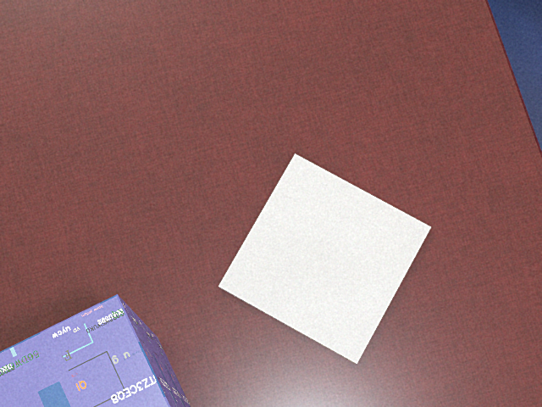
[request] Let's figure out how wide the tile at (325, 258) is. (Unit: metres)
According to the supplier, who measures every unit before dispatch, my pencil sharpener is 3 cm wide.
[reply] Approximately 0.093 metres.
